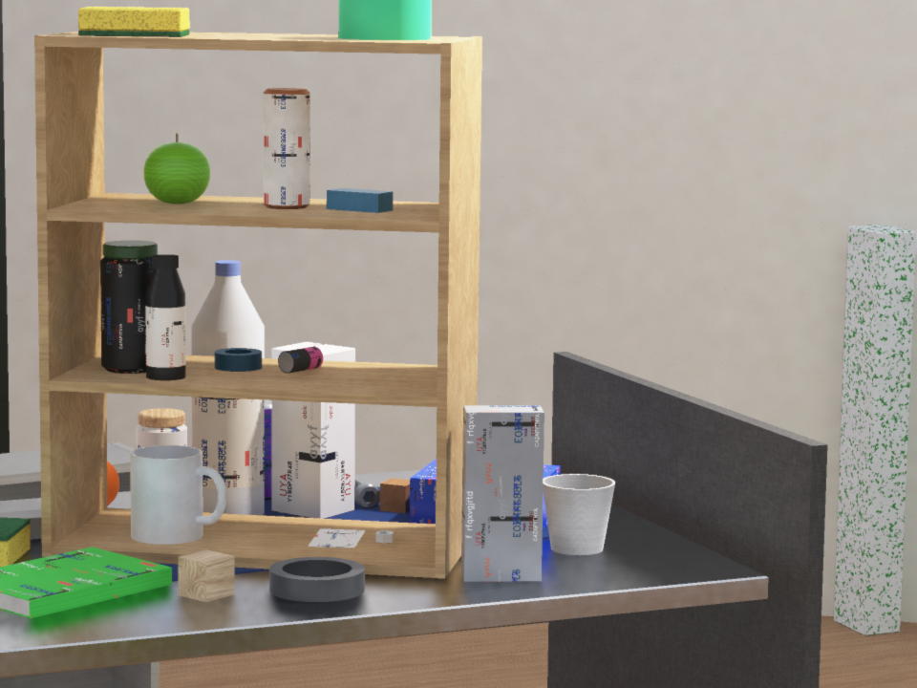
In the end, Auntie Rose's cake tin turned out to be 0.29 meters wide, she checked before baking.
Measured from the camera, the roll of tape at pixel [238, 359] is 2.86 meters away.
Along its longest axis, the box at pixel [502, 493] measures 0.2 meters.
